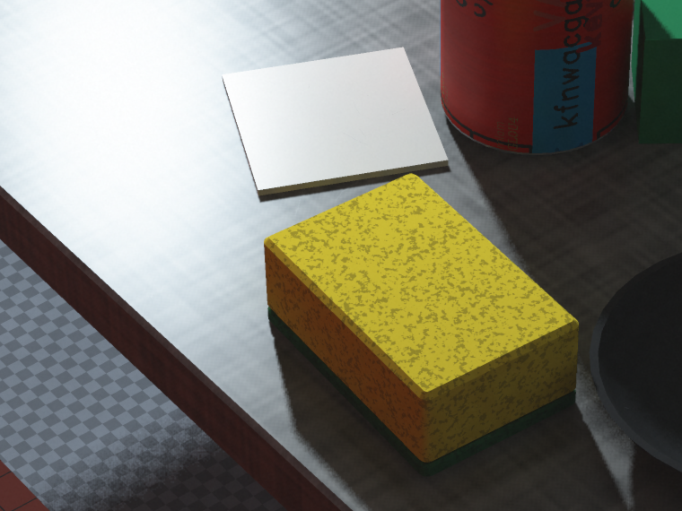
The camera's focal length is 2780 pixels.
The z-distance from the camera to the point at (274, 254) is 981 millimeters.
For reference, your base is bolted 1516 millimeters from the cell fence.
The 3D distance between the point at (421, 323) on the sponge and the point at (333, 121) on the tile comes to 165 millimeters.
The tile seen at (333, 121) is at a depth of 1093 millimeters.
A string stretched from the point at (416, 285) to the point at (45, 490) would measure 1091 millimeters.
